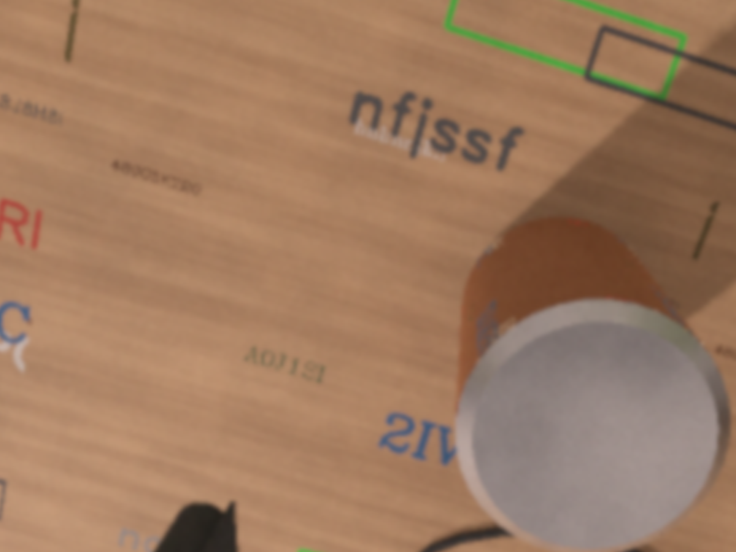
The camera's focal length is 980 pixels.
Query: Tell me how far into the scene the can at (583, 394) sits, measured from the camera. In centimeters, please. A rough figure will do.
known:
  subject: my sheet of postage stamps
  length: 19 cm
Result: It's about 22 cm away.
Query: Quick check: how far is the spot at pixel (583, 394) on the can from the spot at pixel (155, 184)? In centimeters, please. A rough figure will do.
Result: Estimated: 18 cm.
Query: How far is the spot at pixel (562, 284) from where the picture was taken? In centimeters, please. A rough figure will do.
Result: 24 cm or so.
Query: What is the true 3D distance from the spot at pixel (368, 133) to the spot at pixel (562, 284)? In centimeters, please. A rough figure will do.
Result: Roughly 12 cm in a straight line.
